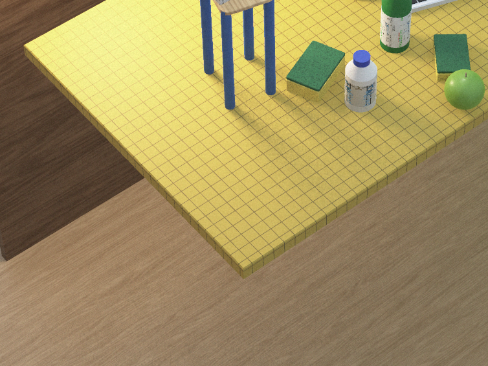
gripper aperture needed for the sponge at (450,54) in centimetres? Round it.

6 cm

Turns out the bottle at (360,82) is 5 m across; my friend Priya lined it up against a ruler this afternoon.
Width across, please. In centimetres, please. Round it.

That 5 m doesn't fit this picture. I'd estimate 5 cm.

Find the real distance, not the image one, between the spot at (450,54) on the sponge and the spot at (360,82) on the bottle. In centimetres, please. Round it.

20 cm

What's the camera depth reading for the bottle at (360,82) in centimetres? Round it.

316 cm

